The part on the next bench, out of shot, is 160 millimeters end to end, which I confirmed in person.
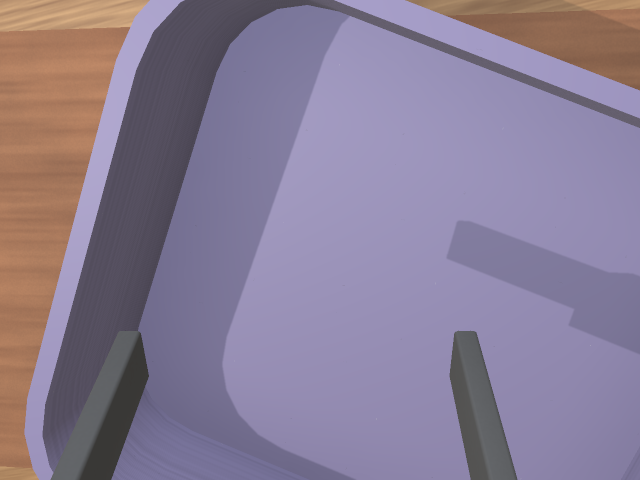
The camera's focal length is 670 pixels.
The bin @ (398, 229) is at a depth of 269 millimeters.
